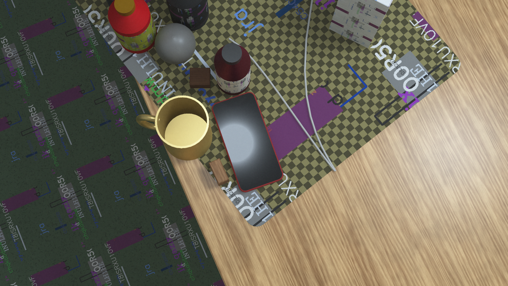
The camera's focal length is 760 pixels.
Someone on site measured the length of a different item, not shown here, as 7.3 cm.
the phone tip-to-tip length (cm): 15.5
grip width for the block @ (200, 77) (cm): 3.3
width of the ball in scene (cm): 6.5
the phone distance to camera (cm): 122.9
